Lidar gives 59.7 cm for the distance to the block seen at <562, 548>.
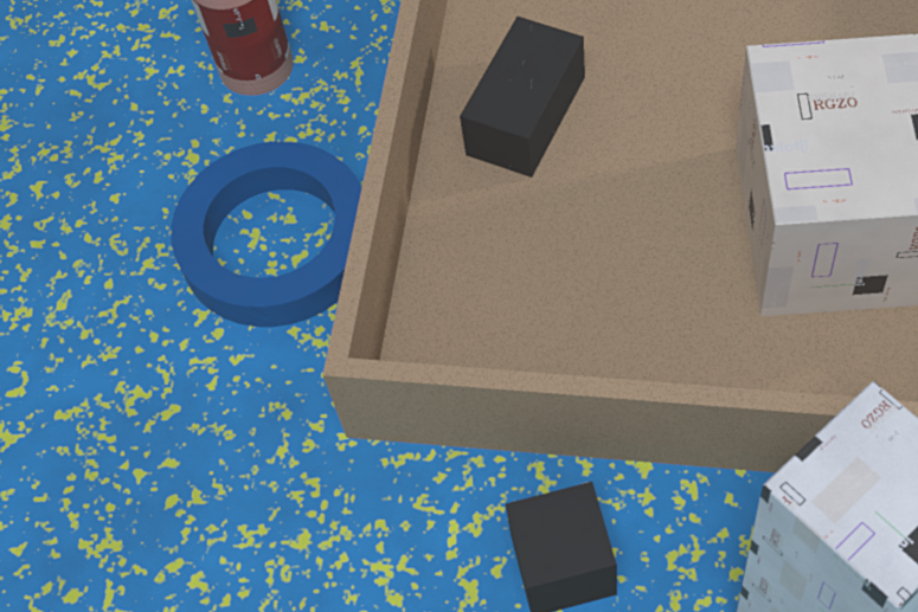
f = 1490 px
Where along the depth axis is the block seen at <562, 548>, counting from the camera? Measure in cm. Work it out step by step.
Depth ≈ 59.7 cm (your figure)
There's nothing to calculate: the depth is 59.7 cm.
